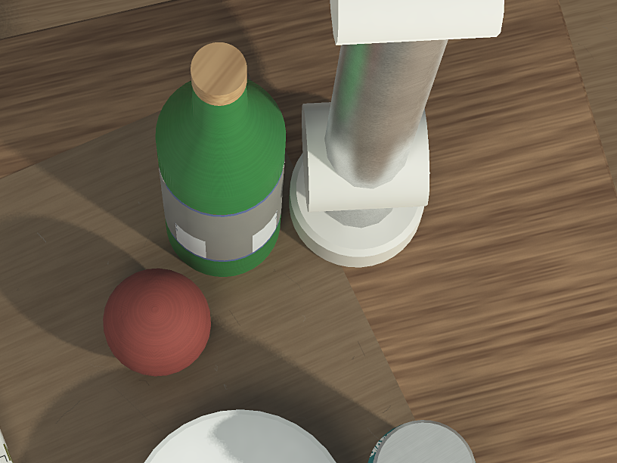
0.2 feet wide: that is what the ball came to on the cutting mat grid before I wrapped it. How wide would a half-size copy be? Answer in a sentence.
Going by the figure you gave, it's 0.1 feet.
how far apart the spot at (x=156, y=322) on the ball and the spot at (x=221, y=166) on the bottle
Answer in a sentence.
Measured point to point, the spot at (x=156, y=322) on the ball and the spot at (x=221, y=166) on the bottle are 0.5 feet apart.
